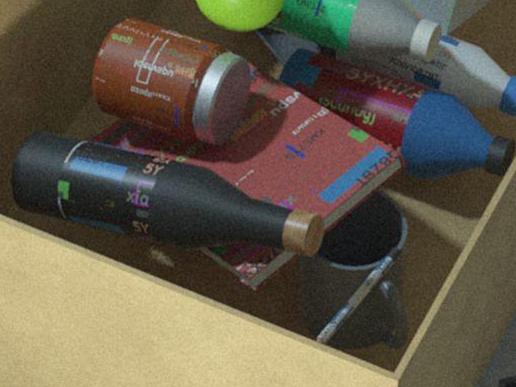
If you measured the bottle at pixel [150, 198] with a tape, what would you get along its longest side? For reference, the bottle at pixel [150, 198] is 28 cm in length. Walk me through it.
Real size ≈ 28.0 cm (your figure)
Answer: 28.0 cm
